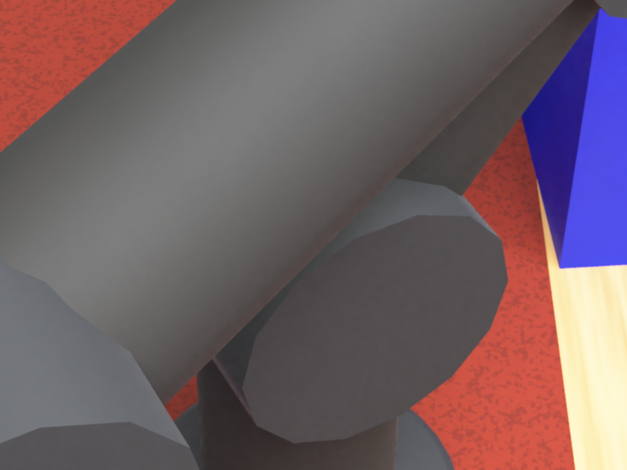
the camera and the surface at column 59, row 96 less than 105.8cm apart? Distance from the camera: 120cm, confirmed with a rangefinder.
No.
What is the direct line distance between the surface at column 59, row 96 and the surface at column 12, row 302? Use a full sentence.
The segment joining the surface at column 59, row 96 and the surface at column 12, row 302 has a length of 69.6cm.
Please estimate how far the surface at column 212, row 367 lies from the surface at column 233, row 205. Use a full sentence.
Measured in 3D, the distance from the surface at column 212, row 367 to the surface at column 233, row 205 is 25.5cm.
